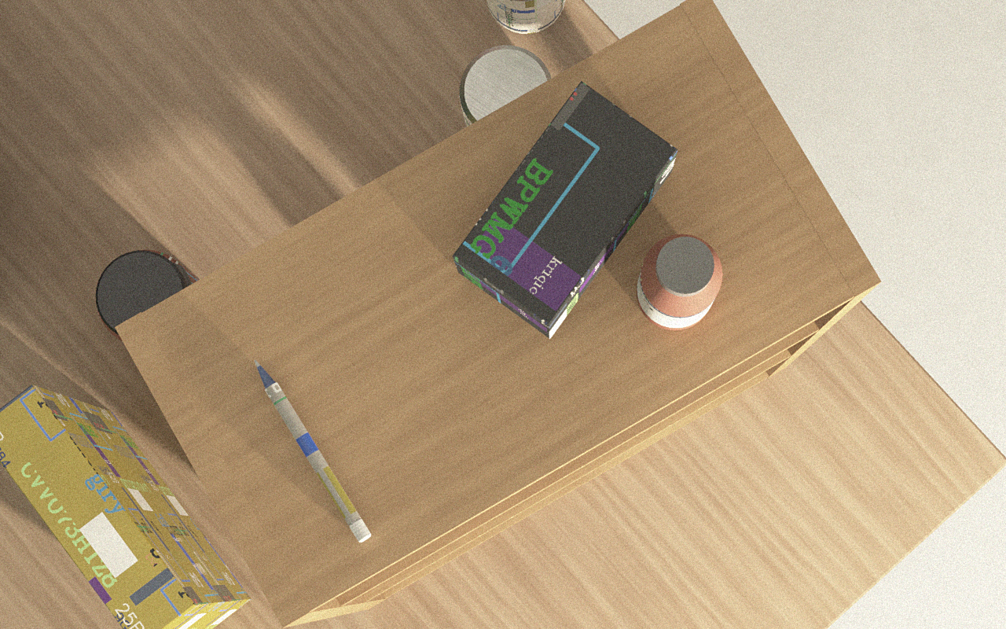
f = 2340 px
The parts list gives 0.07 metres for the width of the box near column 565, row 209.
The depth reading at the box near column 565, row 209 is 1.27 metres.
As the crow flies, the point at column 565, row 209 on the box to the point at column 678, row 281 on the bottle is 0.09 metres.
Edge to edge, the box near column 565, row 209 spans 0.07 metres.
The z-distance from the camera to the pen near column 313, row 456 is 1.32 metres.
